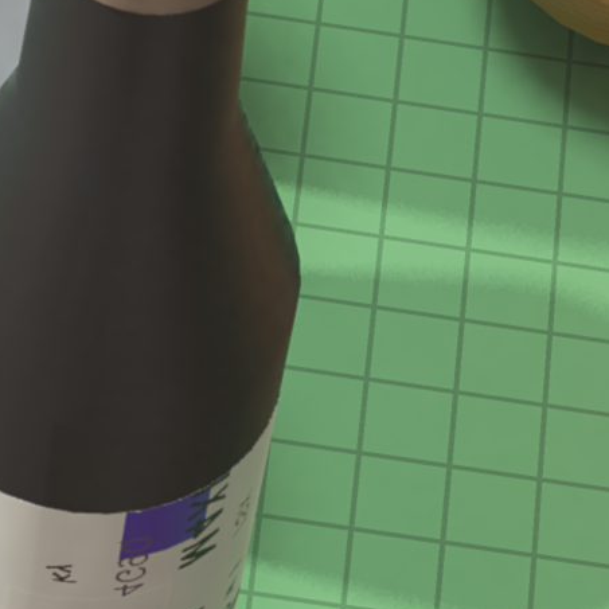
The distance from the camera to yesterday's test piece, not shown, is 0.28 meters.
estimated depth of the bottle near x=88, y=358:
0.626 meters.
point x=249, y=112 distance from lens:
0.848 meters.
